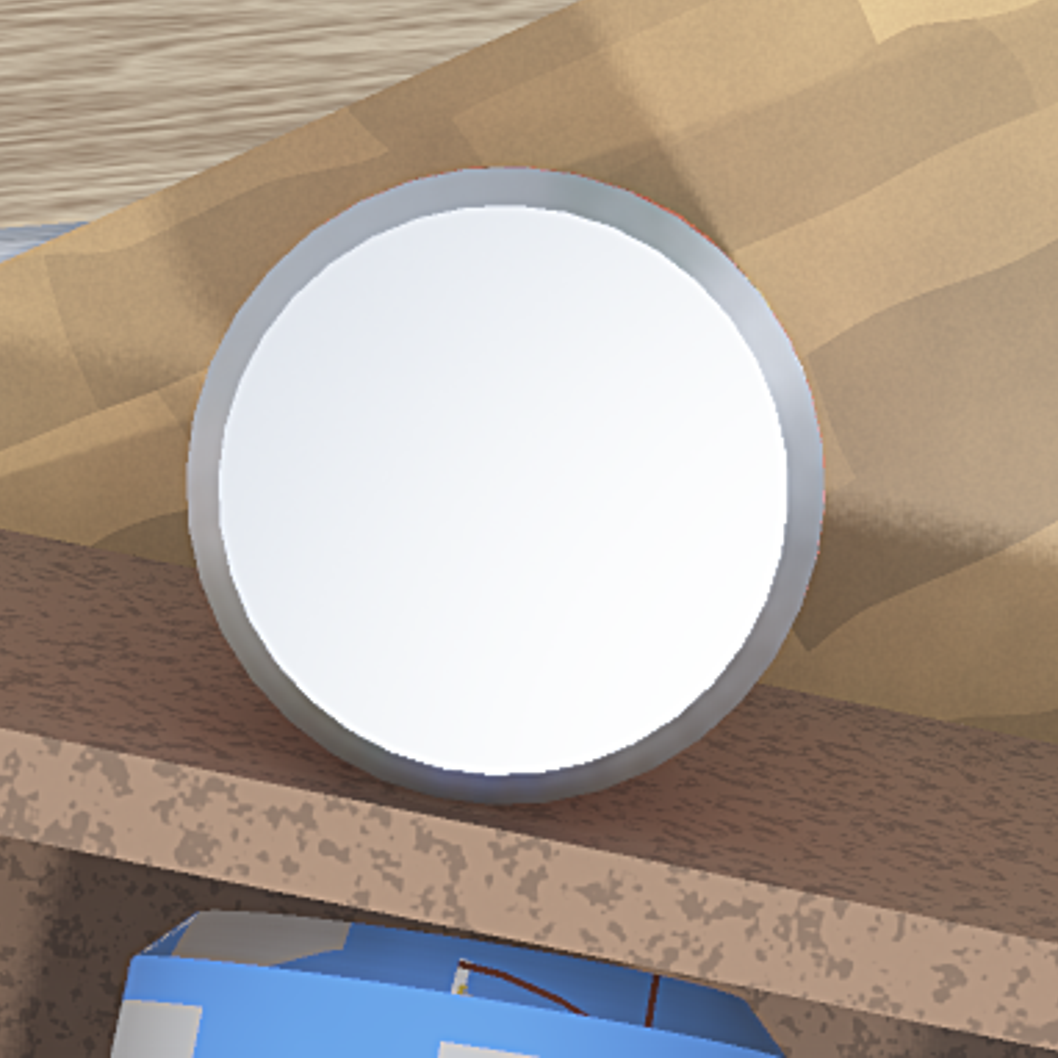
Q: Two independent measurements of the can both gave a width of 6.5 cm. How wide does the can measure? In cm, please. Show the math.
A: Real span = 6.5 cm (your figure)
Answer: 6.5 cm
